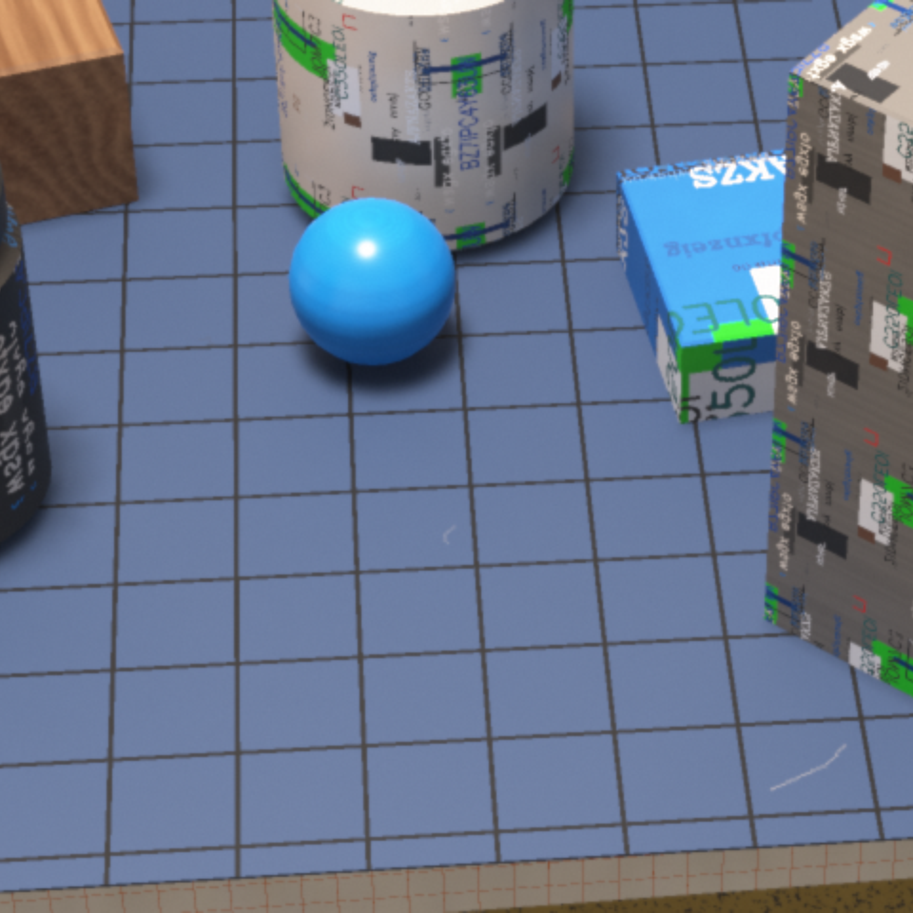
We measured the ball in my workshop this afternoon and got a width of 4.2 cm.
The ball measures 4.2 cm across.
